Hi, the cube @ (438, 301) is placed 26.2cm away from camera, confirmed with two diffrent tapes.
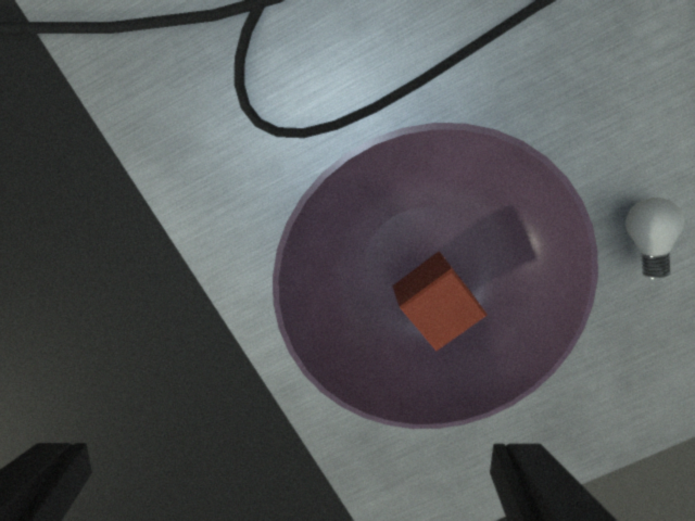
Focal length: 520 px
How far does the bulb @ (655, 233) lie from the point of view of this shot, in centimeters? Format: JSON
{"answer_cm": 26.8}
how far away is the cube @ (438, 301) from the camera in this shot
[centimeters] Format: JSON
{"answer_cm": 26.2}
